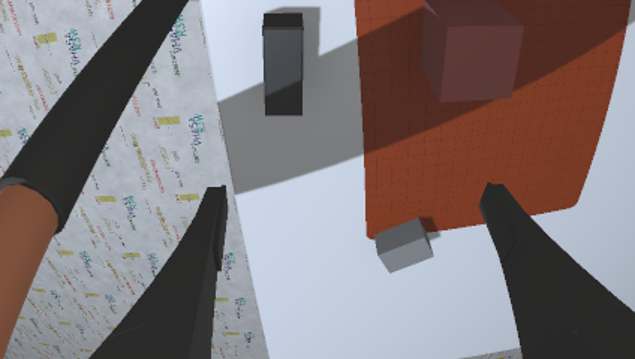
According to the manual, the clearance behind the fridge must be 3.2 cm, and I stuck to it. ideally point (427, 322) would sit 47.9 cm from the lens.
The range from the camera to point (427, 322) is 61.3 cm.
